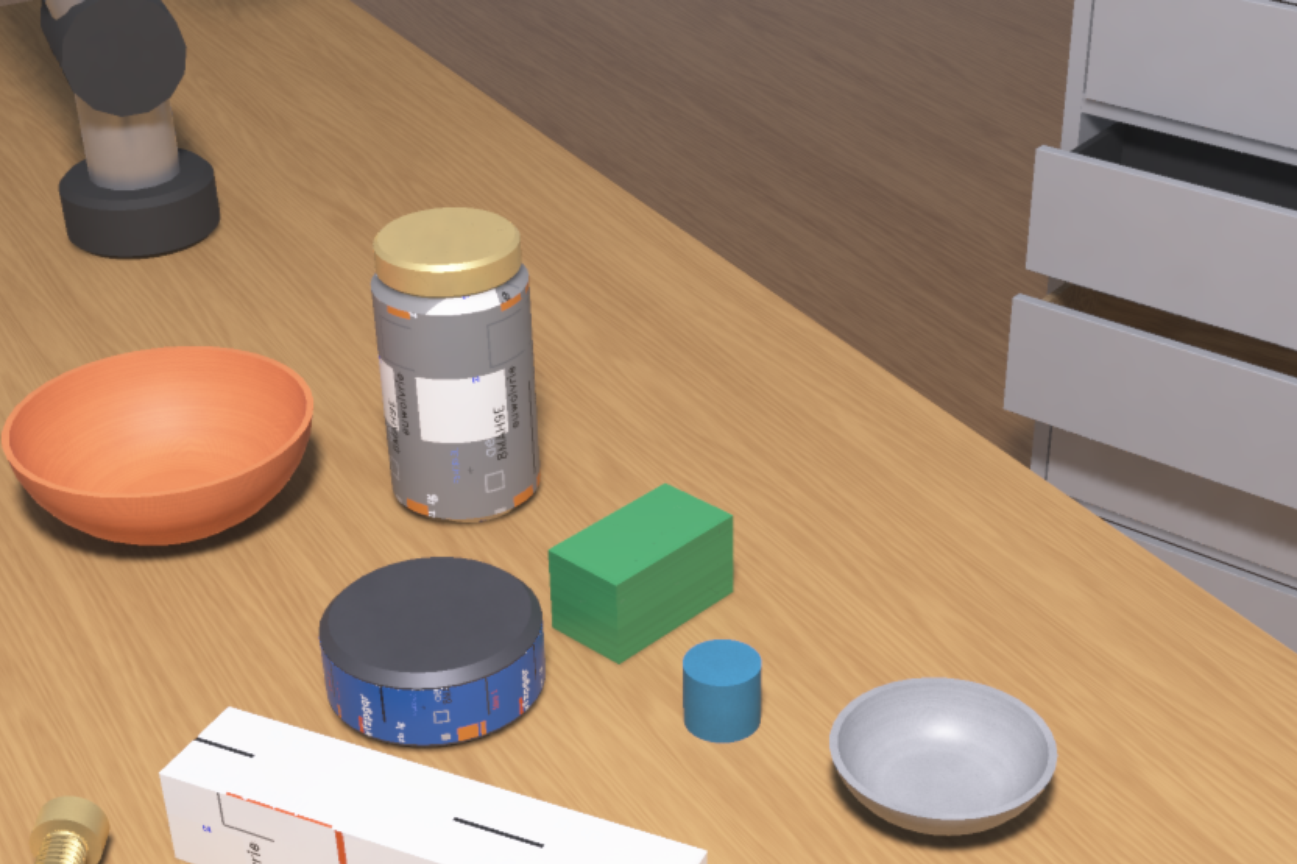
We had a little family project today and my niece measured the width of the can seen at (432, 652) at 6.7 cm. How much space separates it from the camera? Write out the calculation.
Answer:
Actual span: about 6.7 cm (your figure)
Edges: (323, 663), (543, 641)
Apparent span = sqrt((543 - 323)^2 + (663 - 641)^2) = 221 px
Focal length: about 2060 px
Depth = focal length * actual span / apparent span = 2060 * 6.7 / 221 = 62.5 cm
